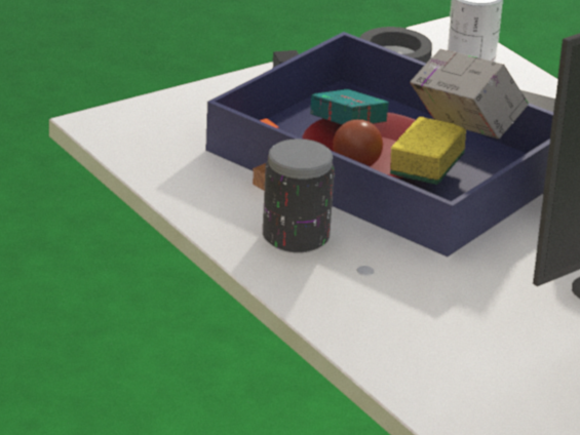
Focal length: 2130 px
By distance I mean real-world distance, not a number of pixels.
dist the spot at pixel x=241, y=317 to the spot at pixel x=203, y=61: 1.08 m
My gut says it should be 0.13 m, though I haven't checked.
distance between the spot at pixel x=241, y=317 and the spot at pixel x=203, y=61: 1.08 m
